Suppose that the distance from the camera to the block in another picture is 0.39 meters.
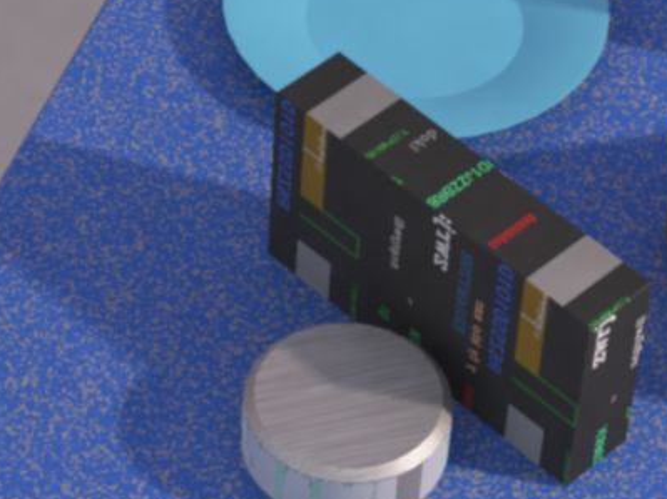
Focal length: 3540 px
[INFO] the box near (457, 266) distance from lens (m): 1.43
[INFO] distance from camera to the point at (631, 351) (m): 1.42
